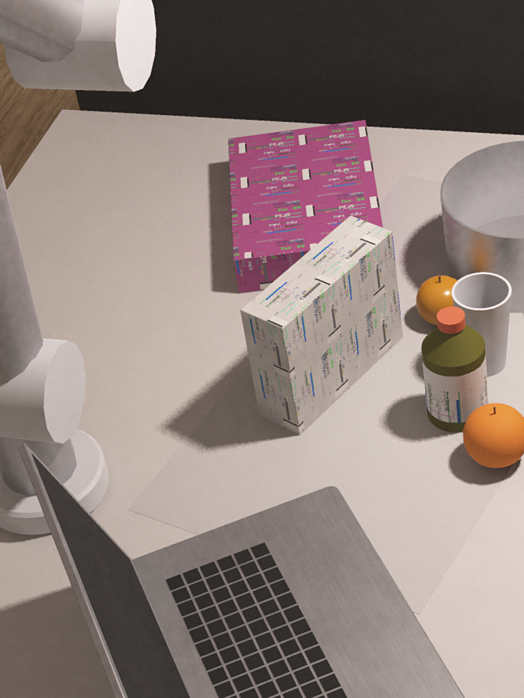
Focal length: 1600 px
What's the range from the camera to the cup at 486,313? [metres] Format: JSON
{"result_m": 1.77}

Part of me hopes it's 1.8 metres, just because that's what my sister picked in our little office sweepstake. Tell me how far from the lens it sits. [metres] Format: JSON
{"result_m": 1.77}

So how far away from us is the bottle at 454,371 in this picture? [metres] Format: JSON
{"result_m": 1.72}

